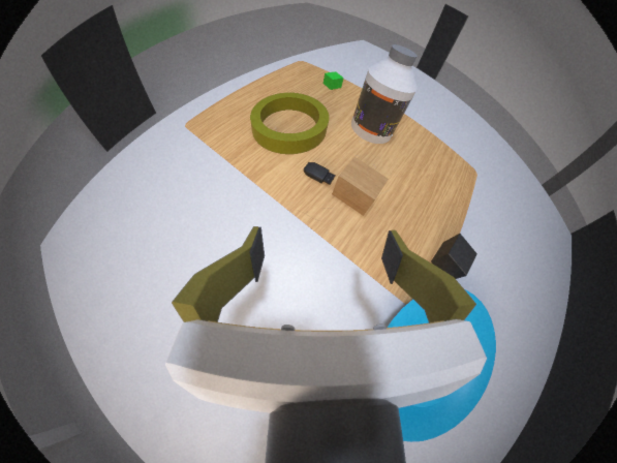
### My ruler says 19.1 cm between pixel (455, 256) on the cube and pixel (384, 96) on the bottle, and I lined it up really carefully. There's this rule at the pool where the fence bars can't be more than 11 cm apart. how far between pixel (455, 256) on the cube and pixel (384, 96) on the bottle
Measured in 3D, the distance from pixel (455, 256) on the cube to pixel (384, 96) on the bottle is 19.1 cm.

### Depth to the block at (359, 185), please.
The block at (359, 185) sits 20.4 cm from the camera.

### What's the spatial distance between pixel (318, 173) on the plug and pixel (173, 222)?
Taking depth into account, pixel (318, 173) on the plug and pixel (173, 222) are 17.4 cm apart.

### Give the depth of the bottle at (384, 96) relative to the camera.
The bottle at (384, 96) sits 20.4 cm from the camera.

